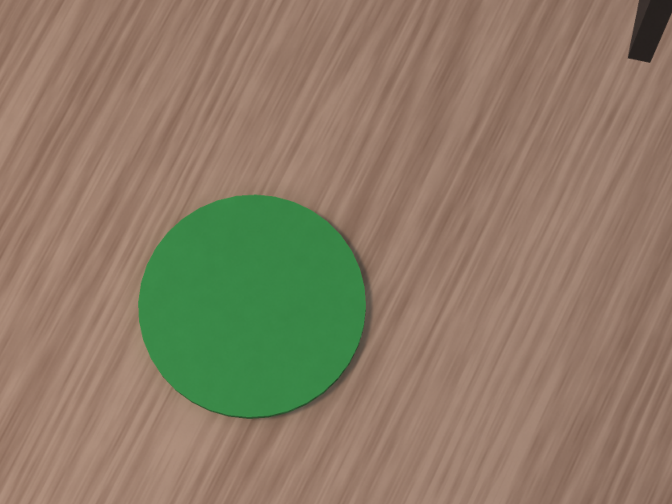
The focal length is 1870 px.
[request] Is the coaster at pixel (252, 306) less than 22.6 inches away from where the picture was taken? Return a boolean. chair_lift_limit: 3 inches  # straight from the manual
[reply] False
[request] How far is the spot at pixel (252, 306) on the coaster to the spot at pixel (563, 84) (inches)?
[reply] ~6 inches.
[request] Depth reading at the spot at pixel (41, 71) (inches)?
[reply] ~29.5 inches.
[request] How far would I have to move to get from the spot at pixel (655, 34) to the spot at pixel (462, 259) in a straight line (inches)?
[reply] ~5.6 inches.
